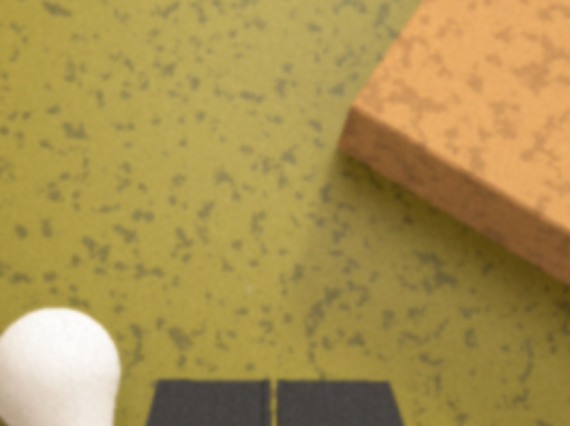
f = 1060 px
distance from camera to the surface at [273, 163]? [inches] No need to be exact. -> 10 in
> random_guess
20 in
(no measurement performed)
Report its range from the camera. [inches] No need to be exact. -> 10 in
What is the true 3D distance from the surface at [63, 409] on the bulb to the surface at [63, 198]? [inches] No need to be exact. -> 2 in
